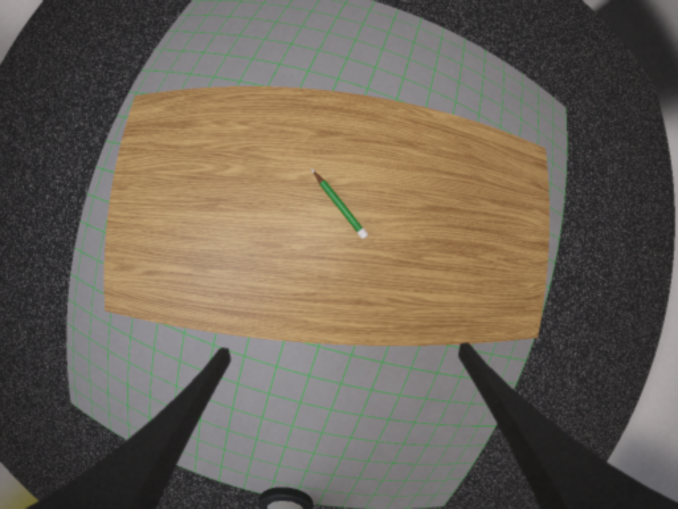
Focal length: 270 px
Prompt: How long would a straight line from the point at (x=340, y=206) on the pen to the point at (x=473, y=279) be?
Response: approx. 20.1 cm

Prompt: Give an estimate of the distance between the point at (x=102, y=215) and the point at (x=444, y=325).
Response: approx. 49.9 cm

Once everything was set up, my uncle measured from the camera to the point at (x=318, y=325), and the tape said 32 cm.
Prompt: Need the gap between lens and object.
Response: 32 cm

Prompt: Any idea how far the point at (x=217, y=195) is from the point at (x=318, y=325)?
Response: approx. 19.9 cm

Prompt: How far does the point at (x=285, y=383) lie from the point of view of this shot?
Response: approx. 31.7 cm

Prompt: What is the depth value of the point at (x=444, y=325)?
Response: approx. 33.7 cm

